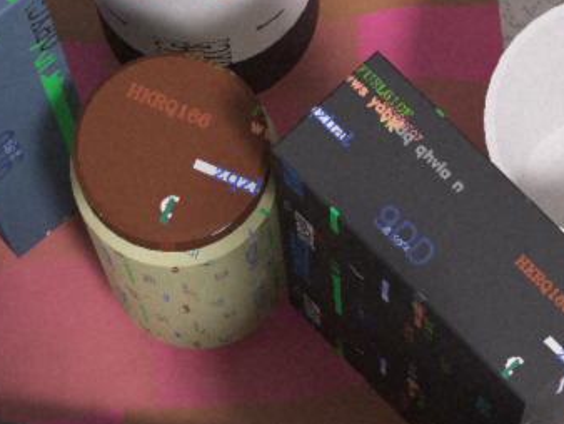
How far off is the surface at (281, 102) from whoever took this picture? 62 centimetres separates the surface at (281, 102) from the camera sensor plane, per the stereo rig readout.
62 centimetres

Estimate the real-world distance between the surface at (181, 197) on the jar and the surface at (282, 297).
9.8 centimetres

